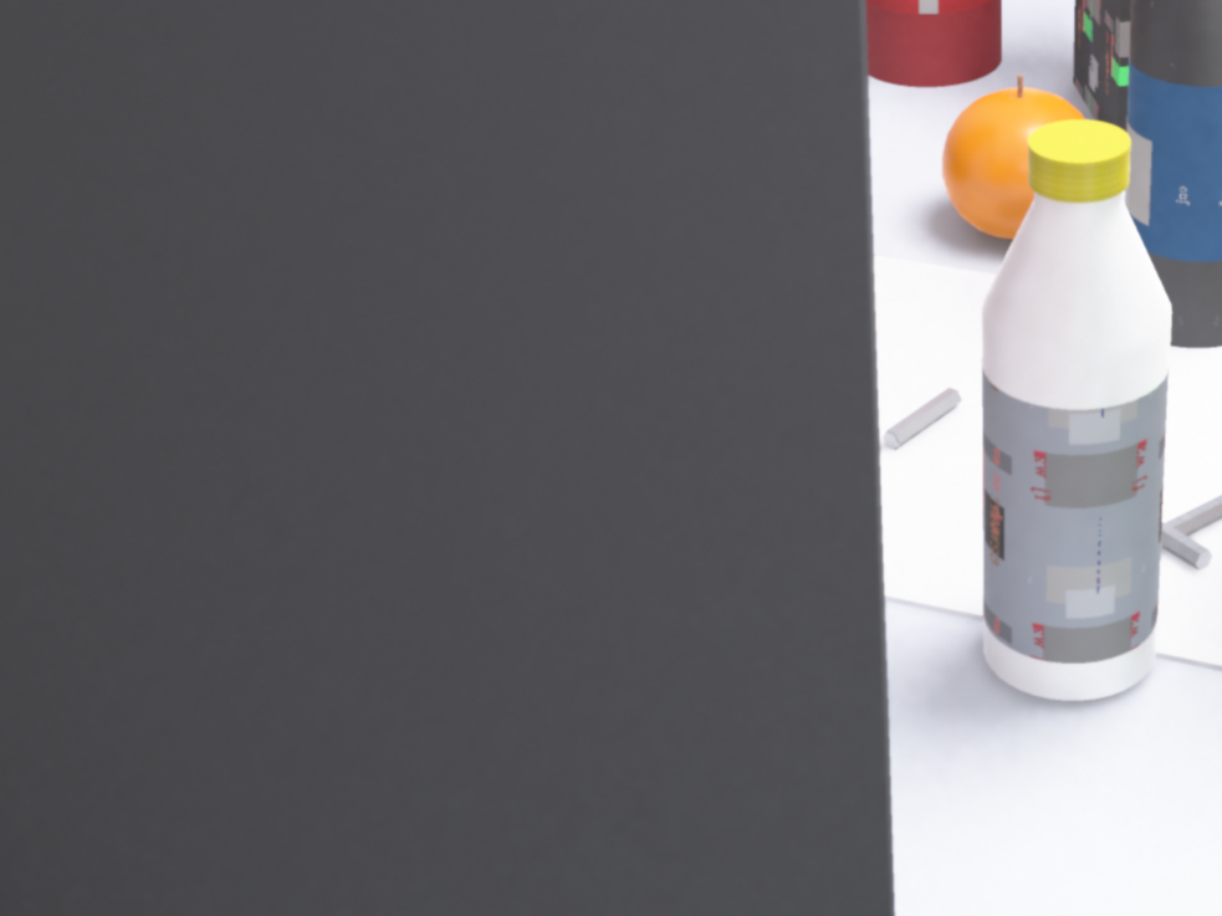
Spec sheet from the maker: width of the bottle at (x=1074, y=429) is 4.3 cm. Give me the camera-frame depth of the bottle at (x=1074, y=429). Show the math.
Real span ≈ 4.3 cm (given)
Opposite edges: (982, 410), (1166, 410)
Span in pixels = 1166 - 982 = 184 px
Focal length ≈ 2320 px
Depth = focal length · real span / span in pixels = 2320 · 4.3 / 184 = 54.2 cm
